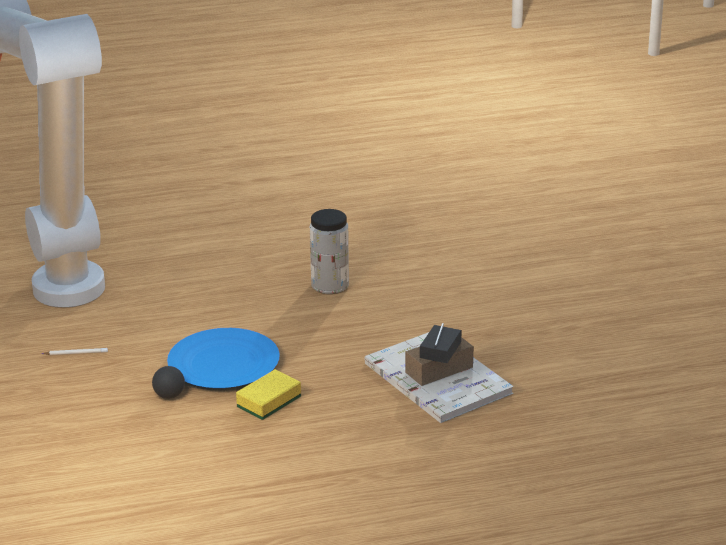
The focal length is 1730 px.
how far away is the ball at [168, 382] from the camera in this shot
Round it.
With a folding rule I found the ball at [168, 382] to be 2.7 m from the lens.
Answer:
2.7 m
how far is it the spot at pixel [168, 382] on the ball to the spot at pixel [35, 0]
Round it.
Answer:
roughly 1.8 m
